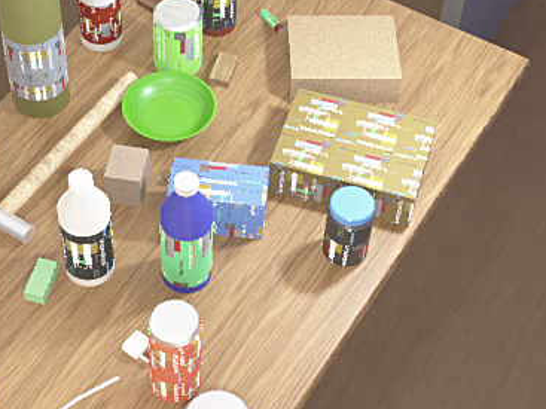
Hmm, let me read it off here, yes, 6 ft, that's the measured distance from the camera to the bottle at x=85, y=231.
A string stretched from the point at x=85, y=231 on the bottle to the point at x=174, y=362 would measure 0.8 ft.
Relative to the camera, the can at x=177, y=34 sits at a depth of 7 ft.
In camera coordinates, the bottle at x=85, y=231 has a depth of 6 ft.
